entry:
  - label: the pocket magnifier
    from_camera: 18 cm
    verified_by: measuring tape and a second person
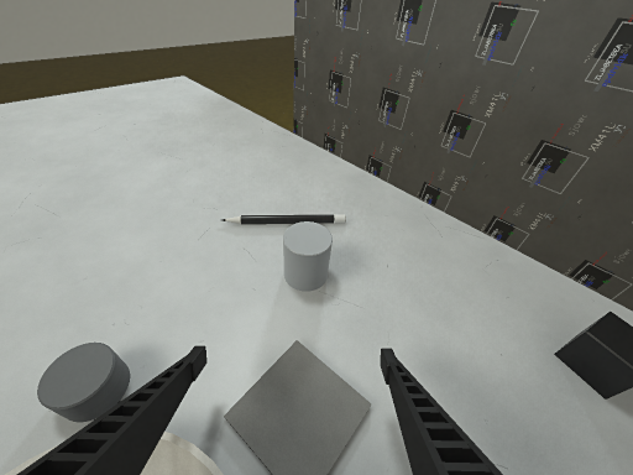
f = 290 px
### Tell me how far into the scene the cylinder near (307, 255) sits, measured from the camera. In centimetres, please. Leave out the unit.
20.6

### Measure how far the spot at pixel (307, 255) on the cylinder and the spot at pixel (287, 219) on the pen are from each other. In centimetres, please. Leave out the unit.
9.1

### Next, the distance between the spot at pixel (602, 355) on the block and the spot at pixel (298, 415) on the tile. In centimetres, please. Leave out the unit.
19.4

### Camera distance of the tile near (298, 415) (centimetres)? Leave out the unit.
16.7

